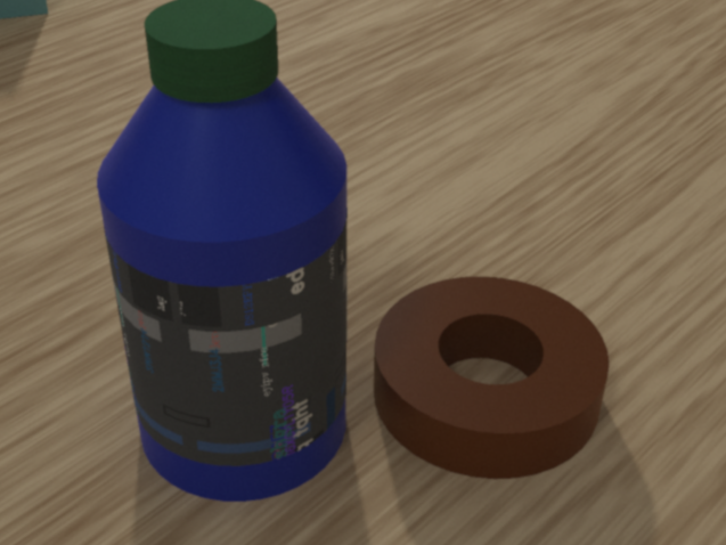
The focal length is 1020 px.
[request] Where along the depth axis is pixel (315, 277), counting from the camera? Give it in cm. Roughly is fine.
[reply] 25cm
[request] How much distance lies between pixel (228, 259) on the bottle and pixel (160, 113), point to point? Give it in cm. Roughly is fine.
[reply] 4cm
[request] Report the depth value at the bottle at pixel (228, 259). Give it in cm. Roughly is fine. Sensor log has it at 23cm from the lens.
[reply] 23cm
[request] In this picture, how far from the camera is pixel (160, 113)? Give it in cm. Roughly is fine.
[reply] 23cm
